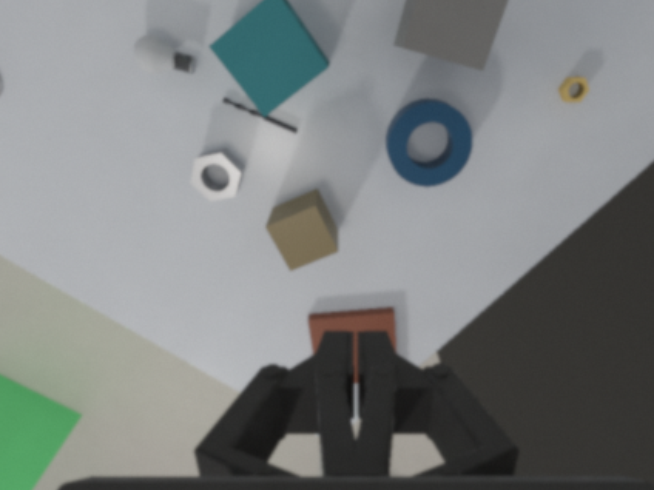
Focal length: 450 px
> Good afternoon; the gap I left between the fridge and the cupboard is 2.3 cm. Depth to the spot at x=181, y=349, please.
41 cm
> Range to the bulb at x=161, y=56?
28.6 cm
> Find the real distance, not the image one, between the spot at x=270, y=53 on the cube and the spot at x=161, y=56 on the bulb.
7.7 cm
